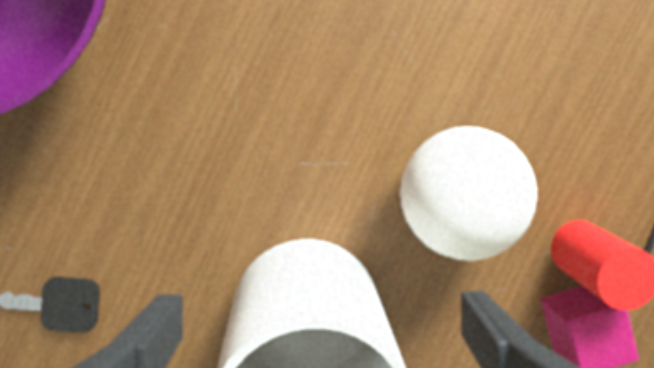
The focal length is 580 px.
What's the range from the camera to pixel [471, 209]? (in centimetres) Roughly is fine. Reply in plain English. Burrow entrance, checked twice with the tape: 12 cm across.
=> In camera coordinates, pixel [471, 209] has a depth of 22 cm.
